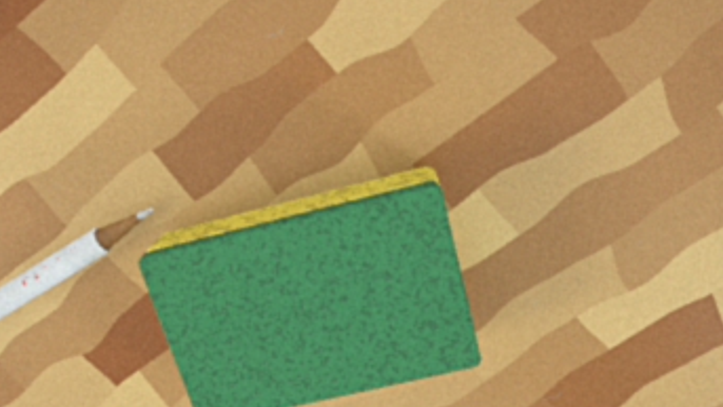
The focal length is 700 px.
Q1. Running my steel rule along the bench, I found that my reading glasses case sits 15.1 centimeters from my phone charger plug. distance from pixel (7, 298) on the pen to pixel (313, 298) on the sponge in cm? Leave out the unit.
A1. 11.2

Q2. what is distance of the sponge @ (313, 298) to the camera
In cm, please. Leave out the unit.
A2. 22.5

